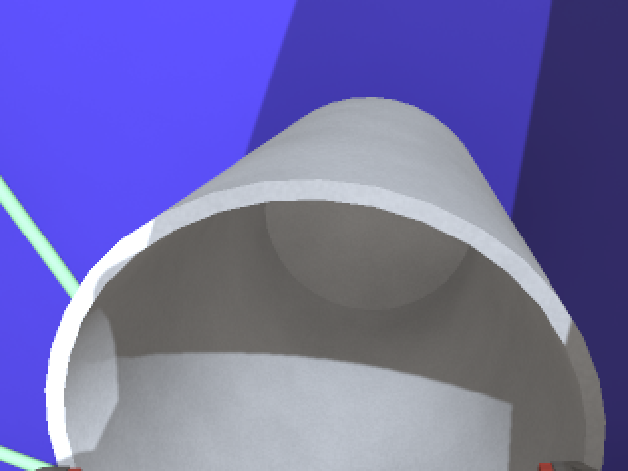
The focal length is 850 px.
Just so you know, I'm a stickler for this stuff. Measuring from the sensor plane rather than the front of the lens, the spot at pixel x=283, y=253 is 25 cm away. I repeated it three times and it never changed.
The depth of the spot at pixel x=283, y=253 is 25 cm.
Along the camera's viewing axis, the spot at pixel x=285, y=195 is 12.5 cm out.
